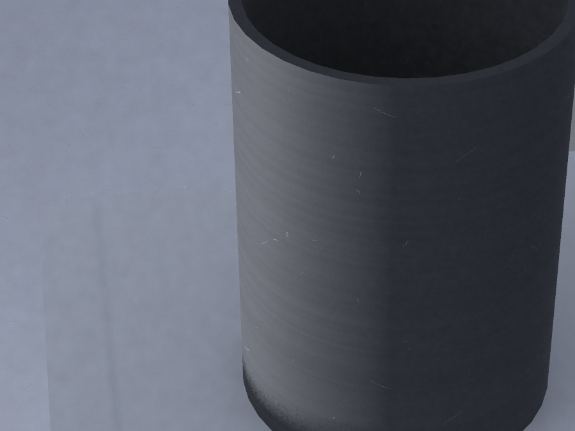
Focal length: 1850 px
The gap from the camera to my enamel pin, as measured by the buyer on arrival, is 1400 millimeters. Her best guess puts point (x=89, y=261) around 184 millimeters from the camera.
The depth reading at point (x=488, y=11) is 453 millimeters.
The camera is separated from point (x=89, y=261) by 521 millimeters.
